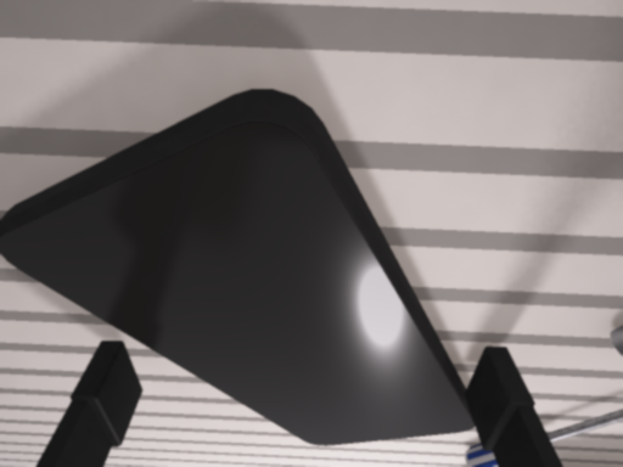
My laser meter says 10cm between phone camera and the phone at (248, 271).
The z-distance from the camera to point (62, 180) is 9cm.
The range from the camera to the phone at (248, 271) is 10cm.
